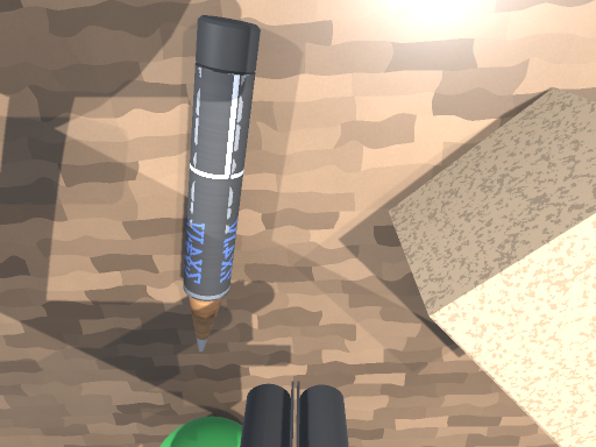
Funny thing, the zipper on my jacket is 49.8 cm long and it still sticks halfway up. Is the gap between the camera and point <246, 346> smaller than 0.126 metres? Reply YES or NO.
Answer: NO.
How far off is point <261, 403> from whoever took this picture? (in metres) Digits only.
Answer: 0.105
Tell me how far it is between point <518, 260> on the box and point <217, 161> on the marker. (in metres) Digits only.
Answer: 0.09
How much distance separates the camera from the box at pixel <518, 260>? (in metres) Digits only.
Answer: 0.1
